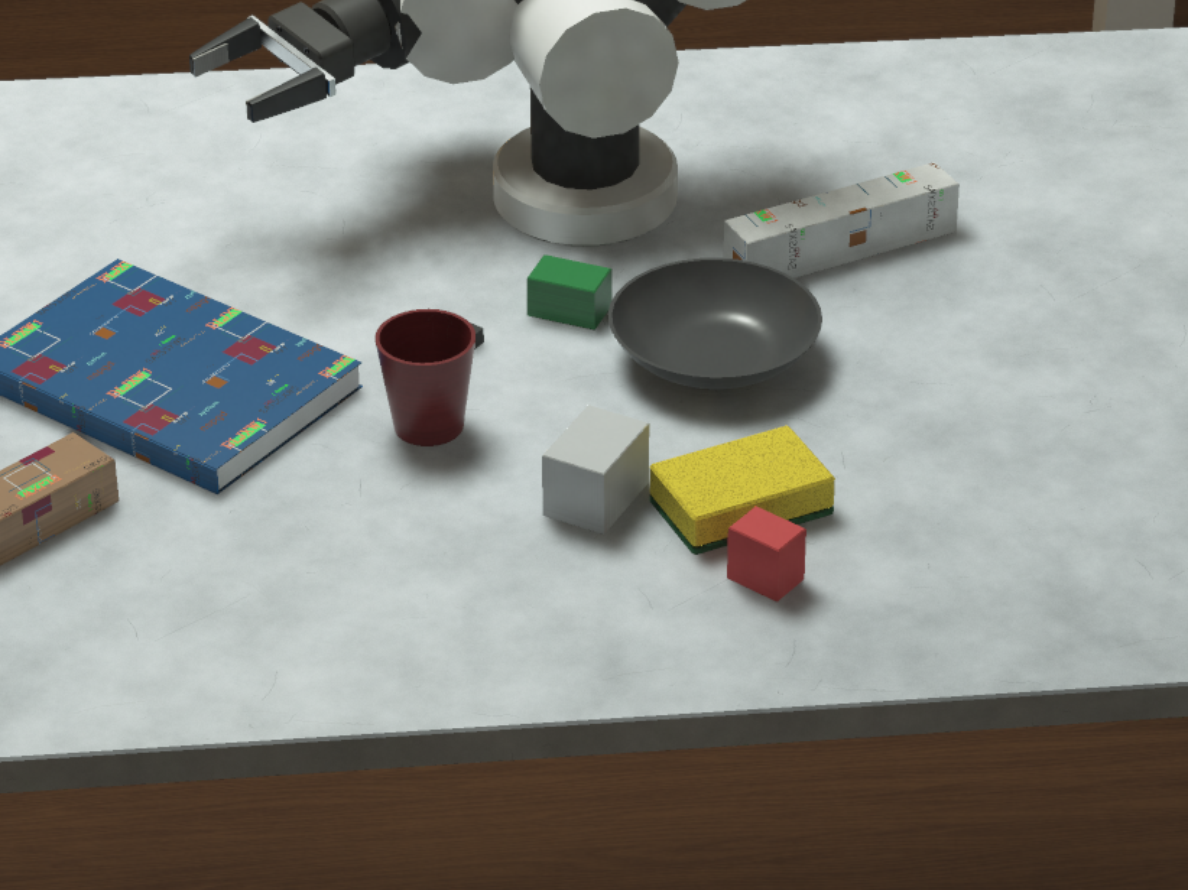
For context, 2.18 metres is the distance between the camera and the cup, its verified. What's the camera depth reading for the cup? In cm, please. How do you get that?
Depth = 218.0 cm (your figure)
So the depth is 218.0 cm.
